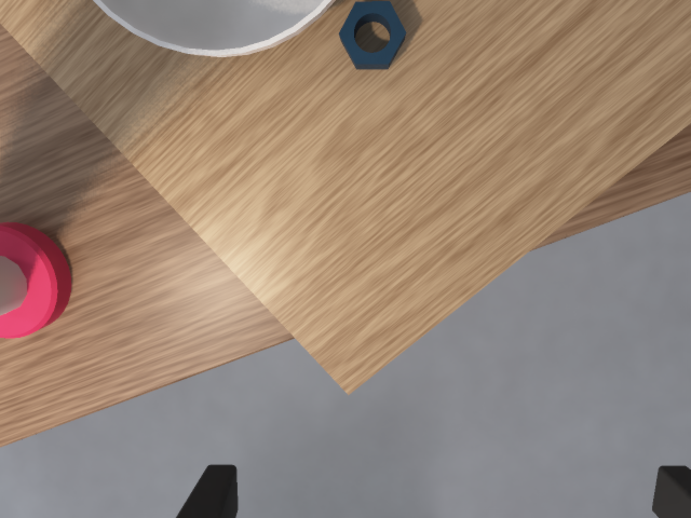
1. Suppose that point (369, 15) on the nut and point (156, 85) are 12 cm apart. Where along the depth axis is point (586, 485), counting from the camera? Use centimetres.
96.7cm
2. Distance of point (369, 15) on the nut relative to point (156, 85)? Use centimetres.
12cm
